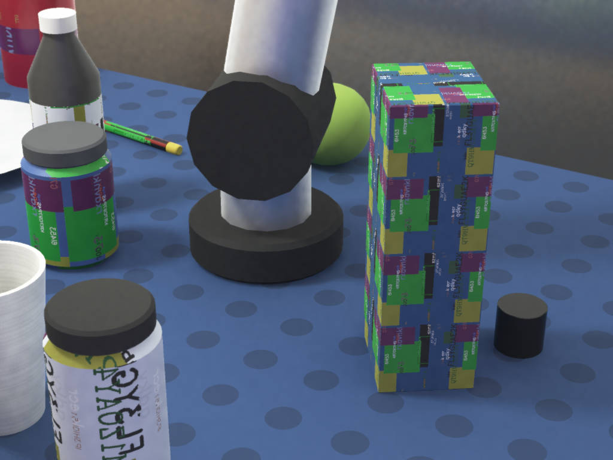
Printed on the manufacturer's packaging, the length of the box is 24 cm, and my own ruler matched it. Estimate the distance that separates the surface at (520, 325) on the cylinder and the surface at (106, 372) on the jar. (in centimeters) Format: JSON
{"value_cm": 35}
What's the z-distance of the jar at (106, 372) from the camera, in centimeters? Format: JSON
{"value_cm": 62.3}
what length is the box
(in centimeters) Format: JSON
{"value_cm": 24}
